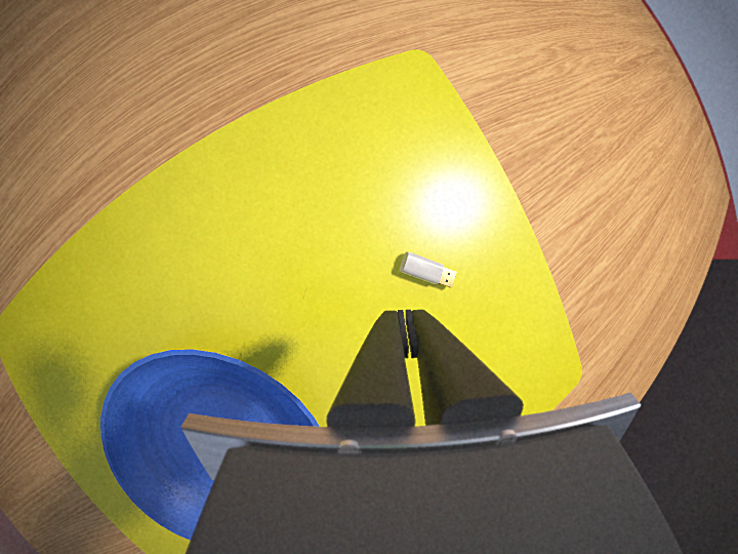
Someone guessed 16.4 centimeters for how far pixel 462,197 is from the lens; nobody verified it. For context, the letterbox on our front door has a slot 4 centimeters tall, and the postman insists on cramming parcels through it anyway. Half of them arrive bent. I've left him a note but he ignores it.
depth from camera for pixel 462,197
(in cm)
22.9

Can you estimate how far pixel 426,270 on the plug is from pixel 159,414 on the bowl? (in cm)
21.3

